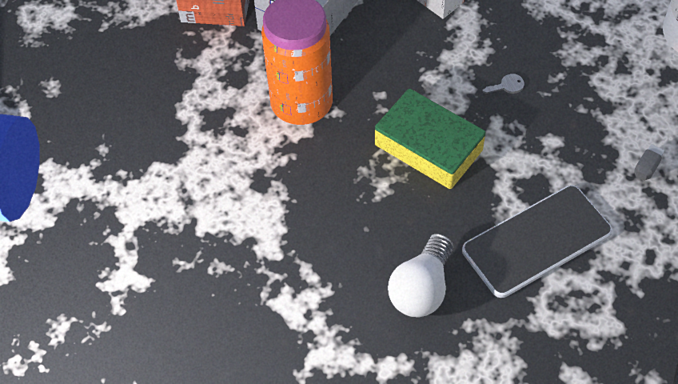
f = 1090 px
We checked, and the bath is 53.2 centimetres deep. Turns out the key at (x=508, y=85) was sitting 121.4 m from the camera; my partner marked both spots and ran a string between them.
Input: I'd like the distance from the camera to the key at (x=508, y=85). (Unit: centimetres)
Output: Roughly 121.4 centimetres. The 121.4 m figure must have the wrong number or unit.
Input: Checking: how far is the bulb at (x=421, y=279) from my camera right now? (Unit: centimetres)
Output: Roughly 102.7 centimetres
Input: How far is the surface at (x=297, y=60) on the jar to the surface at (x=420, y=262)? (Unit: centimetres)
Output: Roughly 23.9 centimetres
